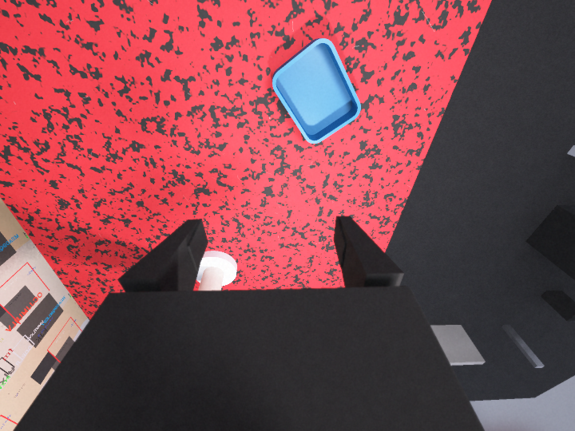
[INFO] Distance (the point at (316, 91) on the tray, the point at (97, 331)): 335 mm
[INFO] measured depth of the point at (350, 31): 291 mm
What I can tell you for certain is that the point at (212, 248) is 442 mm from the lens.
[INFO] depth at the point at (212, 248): 442 mm
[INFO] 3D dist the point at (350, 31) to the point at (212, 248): 377 mm
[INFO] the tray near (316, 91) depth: 297 mm
